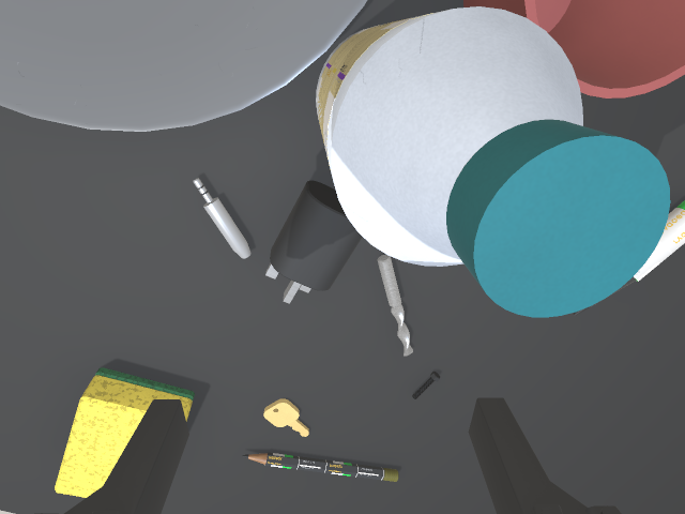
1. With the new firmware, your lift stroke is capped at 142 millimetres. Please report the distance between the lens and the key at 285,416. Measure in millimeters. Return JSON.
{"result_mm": 299}
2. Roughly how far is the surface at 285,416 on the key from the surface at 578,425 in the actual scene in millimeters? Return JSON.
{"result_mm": 250}
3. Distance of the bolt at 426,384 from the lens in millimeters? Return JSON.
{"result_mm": 297}
